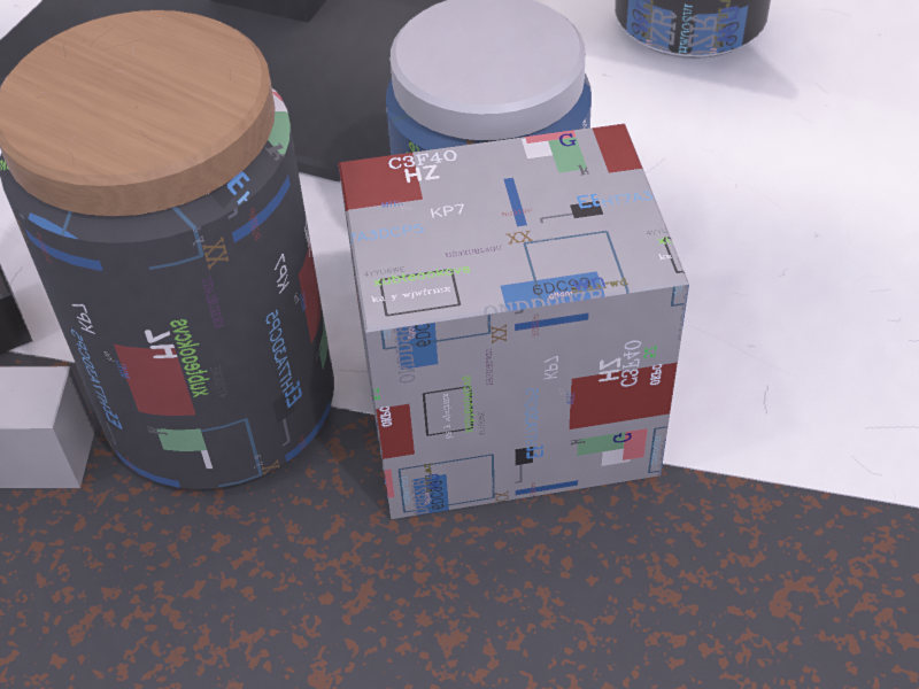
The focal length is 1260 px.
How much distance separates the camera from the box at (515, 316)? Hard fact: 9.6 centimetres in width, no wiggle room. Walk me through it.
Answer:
Physical size ≈ 9.6 cm (from the question)
Edge pixels: (363, 341), (687, 295)
Apparent size = √((687 - 363)² + (341 - 295)²) = 327 px
Distance from the camera = focal length · physical size / apparent size = 1260 · 9.6 / 327 = 37.0 cm
